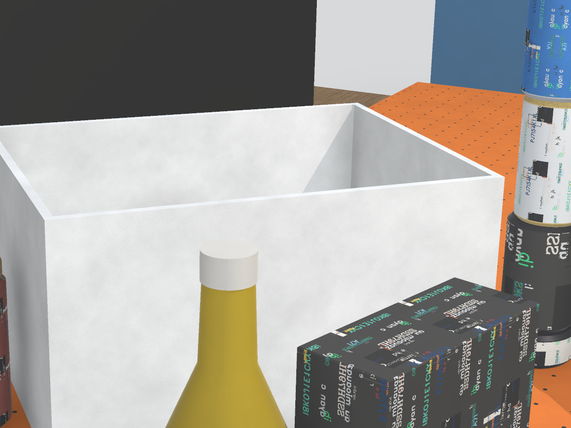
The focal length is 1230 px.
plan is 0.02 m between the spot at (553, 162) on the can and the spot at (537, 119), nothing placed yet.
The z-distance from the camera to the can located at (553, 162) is 1.16 m.
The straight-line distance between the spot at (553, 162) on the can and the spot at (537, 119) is 0.04 m.
